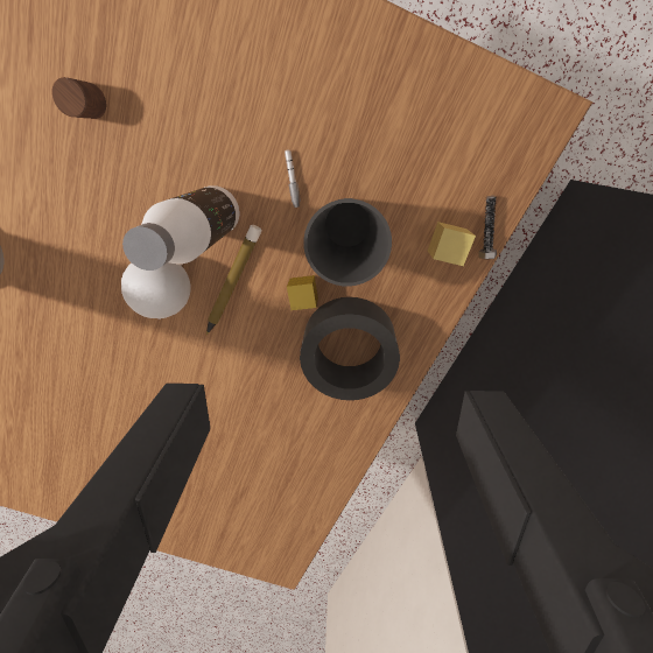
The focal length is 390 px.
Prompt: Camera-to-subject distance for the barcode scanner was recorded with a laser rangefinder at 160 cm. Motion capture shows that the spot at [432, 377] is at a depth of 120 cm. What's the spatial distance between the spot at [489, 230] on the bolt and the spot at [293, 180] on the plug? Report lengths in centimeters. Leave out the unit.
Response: 19.9

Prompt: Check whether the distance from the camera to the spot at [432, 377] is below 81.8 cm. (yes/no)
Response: No.

